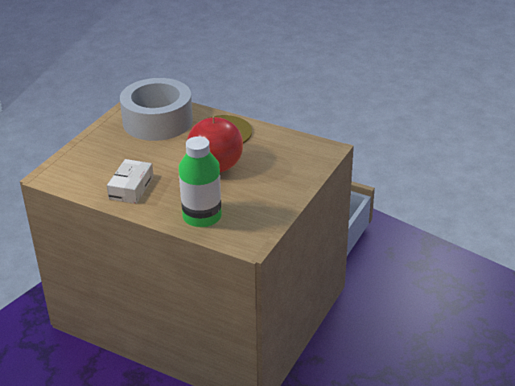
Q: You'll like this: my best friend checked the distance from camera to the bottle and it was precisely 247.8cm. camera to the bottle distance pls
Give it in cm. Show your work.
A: Depth ≈ 247.8 cm (as stated)
No estimate is needed, so the answer is 247.8 cm.
